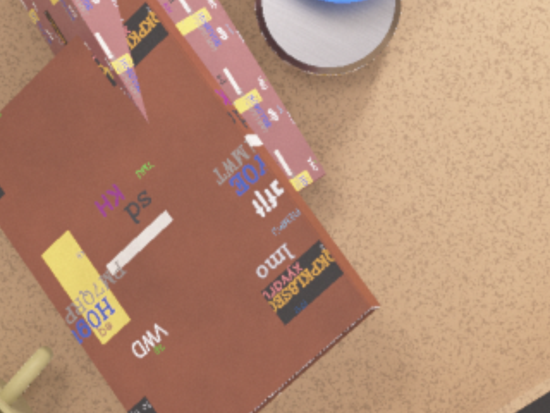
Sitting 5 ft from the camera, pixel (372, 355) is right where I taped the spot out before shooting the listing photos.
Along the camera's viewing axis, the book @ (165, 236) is 5 ft out.
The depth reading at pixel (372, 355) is 5 ft.
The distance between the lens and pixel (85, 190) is 5 ft.
